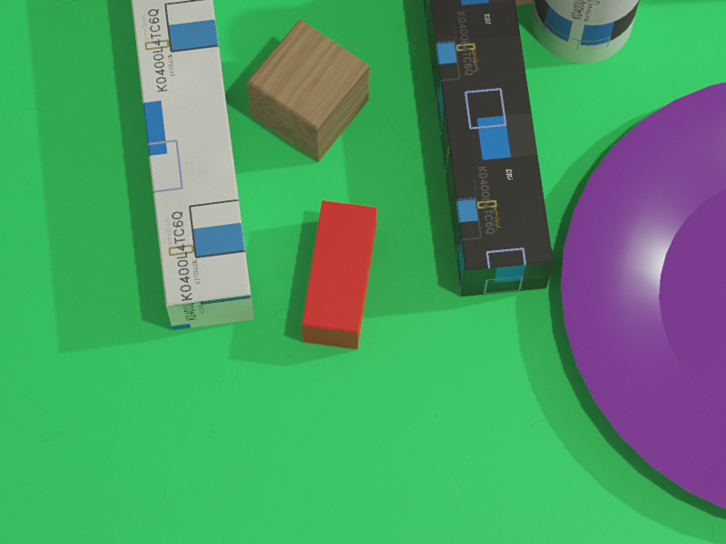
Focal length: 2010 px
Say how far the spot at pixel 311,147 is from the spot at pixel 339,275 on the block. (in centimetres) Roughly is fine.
Around 8cm
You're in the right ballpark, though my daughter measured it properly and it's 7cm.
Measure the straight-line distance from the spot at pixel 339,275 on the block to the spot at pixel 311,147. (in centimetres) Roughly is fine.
7cm
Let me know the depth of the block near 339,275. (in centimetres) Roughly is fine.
Around 90cm
